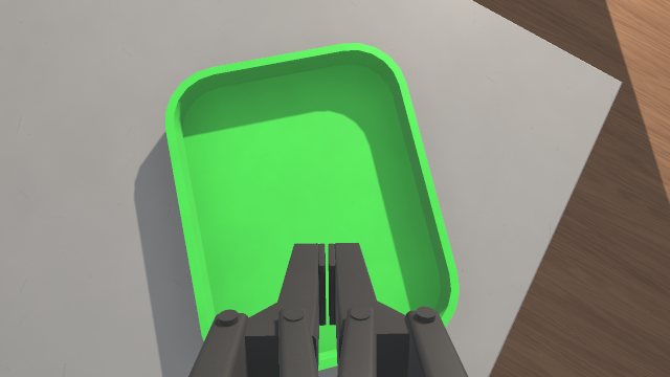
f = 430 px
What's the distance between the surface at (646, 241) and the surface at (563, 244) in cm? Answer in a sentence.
My estimate is 24.6cm.
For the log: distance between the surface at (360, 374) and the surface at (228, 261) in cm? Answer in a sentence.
It's about 30.6cm.
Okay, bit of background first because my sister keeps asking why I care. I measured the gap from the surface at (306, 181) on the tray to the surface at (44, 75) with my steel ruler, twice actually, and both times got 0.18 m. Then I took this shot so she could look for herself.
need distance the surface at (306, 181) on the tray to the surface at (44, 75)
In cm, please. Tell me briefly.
Using the given value, 18cm.
